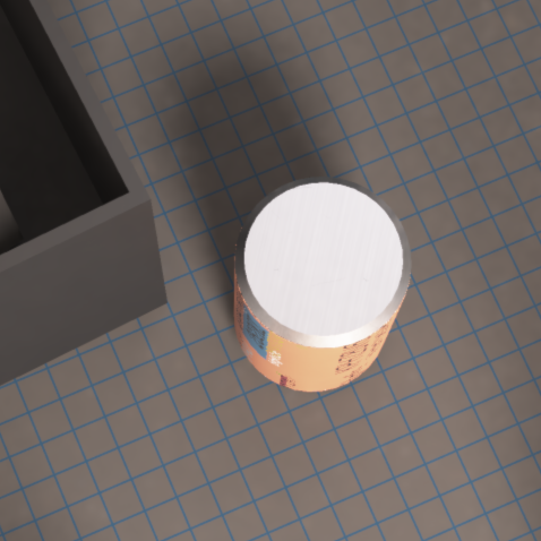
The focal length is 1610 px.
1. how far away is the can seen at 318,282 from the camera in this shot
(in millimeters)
666
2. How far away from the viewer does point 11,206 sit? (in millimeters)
782
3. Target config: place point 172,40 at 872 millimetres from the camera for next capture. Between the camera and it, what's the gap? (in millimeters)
809
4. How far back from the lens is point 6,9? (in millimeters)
783
